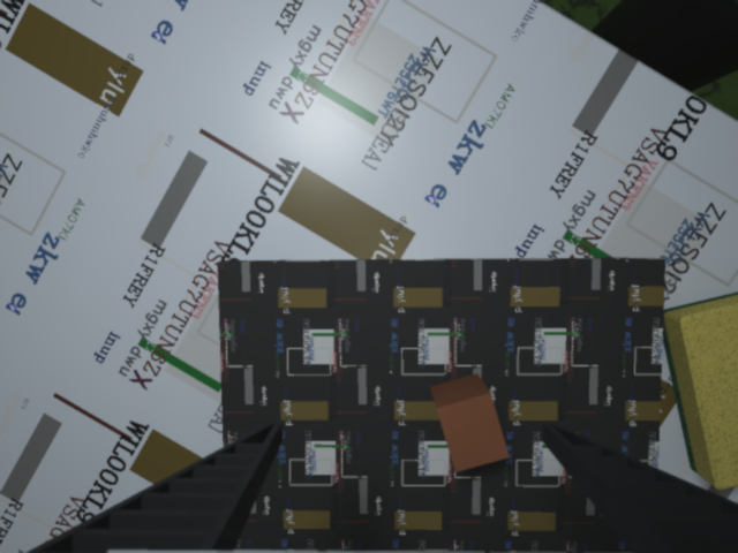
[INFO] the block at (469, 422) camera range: 26.6cm
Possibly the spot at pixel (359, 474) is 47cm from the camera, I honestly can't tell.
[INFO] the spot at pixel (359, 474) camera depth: 30.8cm
